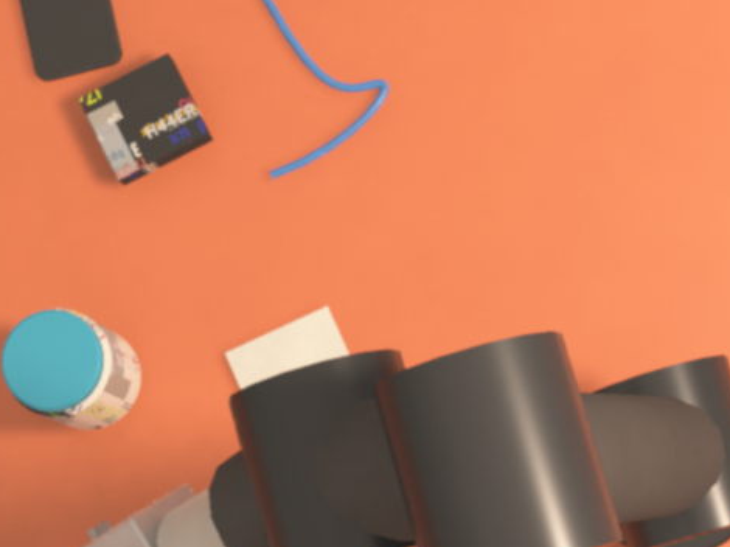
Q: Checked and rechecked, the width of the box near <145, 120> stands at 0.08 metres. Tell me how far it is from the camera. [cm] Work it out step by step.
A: Real size ≈ 8.0 cm, as given
Edges: (99, 142), (191, 96)
Size in the image = √((191 - 99)² + (142 - 96)²) = 103 px
Focal length ≈ 2210 px
Depth = focal length × real size / size in the image = 2210 × 8.0 / 103 = 171.7 cm
